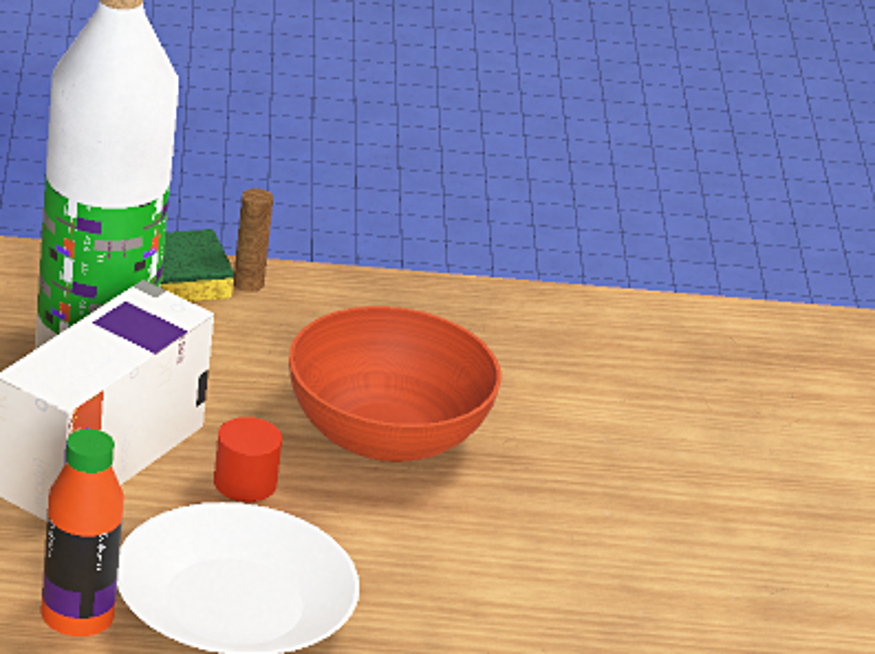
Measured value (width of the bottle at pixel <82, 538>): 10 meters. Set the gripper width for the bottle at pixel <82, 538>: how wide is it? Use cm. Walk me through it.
10 meters can't be right, so I'll go by the picture.
Depth: about 209.9 cm
Edges: (46, 530), (121, 535)
Size in the image = sqrt((121 - 46)^2 + (535 - 530)^2) = 75 px
Focal length: about 3290 px
Real size = depth * size in the image / focal length = 209.9 * 75 / 3290 = 4.8 cm
